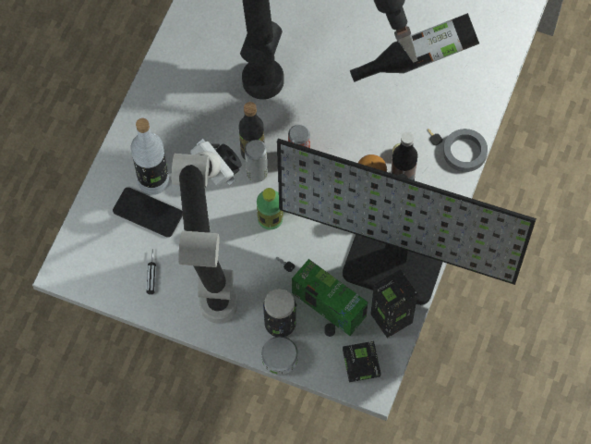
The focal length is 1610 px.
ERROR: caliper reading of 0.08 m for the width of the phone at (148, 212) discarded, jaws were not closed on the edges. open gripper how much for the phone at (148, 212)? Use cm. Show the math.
Depth ≈ 390.8 cm
Edge pixels: (141, 226), (153, 198)
Apparent span = √((153 - 141)² + (226 - 198)²) = 30 px
True span = depth × apparent span / focal length = 390.8 × 30 / 1610 = 7.3 cm
